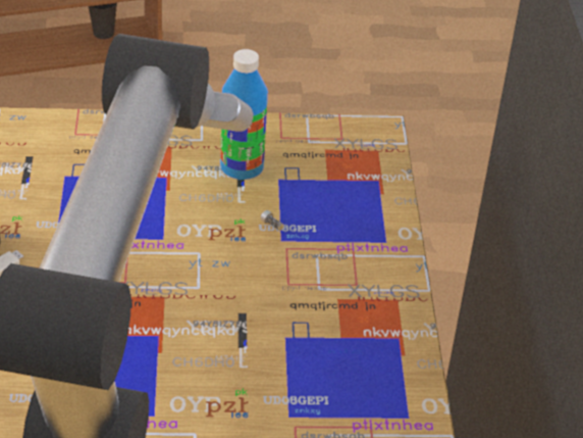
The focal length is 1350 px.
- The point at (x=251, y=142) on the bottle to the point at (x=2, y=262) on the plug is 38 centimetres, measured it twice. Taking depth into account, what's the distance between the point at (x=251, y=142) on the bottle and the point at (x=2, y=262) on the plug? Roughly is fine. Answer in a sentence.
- A straight line from the point at (x=251, y=142) on the bottle to the point at (x=2, y=262) on the plug would be 38 centimetres long.
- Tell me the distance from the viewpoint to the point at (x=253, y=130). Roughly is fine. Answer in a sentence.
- The camera is separated from the point at (x=253, y=130) by 187 centimetres.
